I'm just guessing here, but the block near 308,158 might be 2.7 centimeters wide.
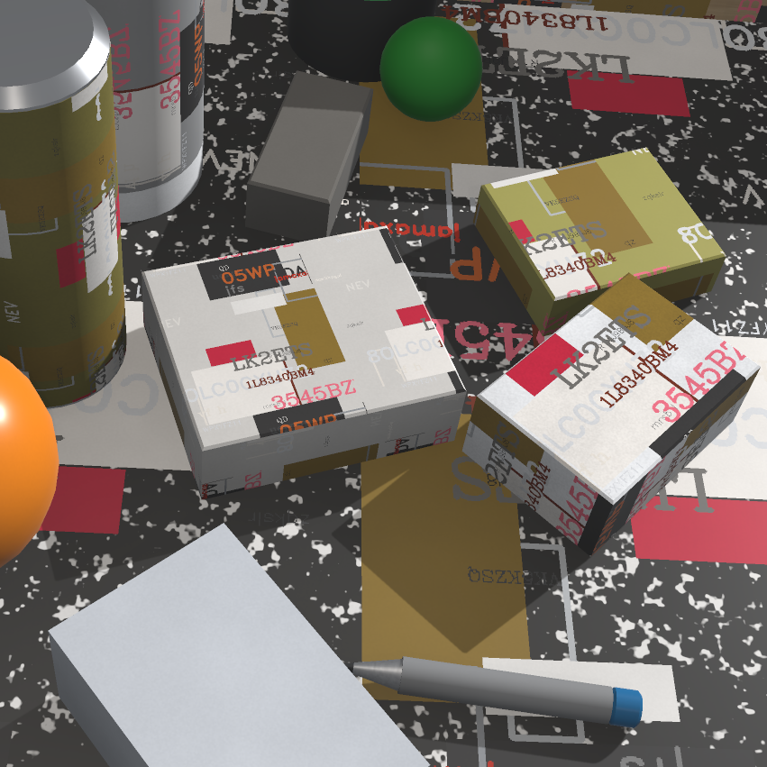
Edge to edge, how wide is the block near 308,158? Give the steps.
Distance ≈ 51.3 cm
Edge pixels: (265, 141), (351, 173)
Size in pixels = √((351 - 265)² + (173 - 141)²) = 92 px
Focal length ≈ 1420 px
Physical size = distance × size in pixels / focal length = 51.3 × 92 / 1420 = 3.3 cm
